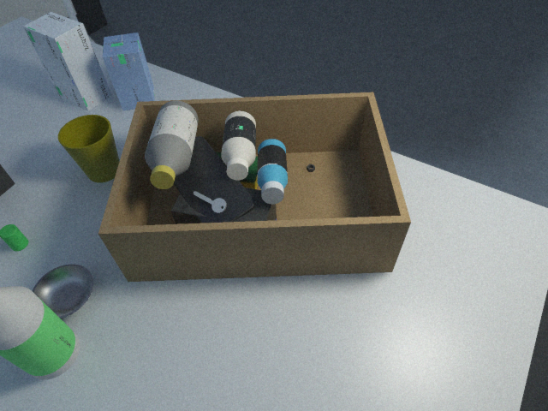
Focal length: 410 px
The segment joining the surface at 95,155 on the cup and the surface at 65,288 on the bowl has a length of 21.3 cm.
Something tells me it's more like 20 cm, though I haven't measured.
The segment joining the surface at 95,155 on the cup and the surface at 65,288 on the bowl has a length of 21.3 cm.
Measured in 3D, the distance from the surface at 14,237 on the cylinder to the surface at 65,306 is 14 cm.
